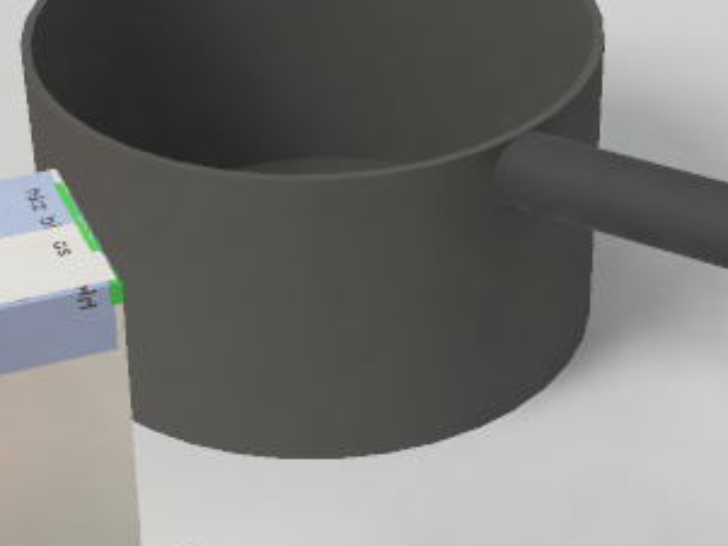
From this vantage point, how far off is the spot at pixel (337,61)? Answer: 101cm
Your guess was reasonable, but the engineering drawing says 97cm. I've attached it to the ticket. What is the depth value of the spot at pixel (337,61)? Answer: 97cm
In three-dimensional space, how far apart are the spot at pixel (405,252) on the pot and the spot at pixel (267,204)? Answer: 4cm
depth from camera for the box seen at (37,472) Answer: 62cm
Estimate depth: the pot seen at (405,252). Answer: 83cm
